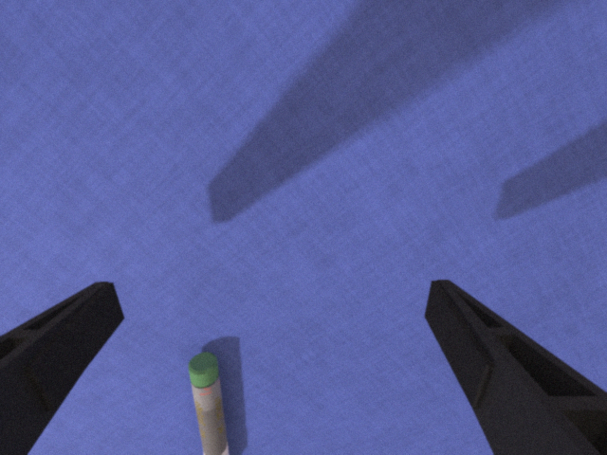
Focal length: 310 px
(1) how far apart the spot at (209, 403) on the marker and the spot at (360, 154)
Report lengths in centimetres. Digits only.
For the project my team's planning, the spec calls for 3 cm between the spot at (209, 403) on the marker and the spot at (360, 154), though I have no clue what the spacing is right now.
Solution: 13
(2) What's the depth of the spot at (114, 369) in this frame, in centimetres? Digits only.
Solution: 15
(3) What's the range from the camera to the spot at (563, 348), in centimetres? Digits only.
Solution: 14
